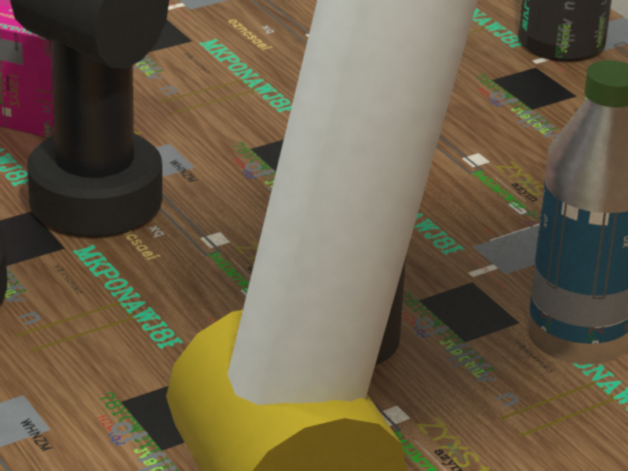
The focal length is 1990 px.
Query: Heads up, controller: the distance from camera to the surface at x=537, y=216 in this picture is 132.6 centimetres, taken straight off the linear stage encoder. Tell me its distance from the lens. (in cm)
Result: 132.6
